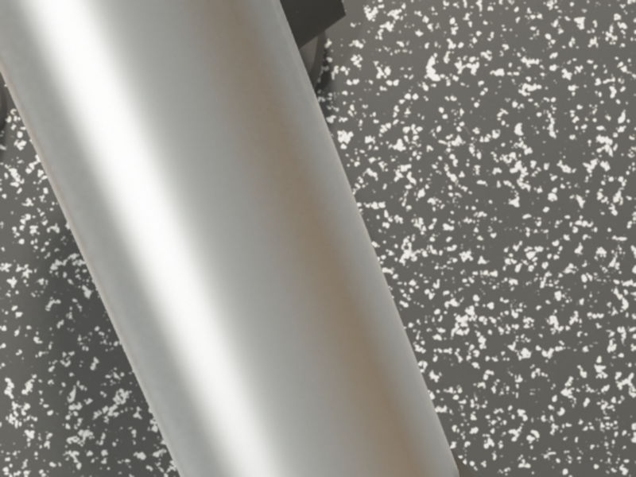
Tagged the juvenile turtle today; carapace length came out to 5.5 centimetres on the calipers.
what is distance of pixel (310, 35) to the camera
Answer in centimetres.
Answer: 76.9 centimetres.
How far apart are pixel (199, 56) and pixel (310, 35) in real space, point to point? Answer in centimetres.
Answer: 31.2 centimetres.
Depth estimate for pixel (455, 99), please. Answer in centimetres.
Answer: 90.2 centimetres.
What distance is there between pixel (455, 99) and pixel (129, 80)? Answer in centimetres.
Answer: 46.2 centimetres.
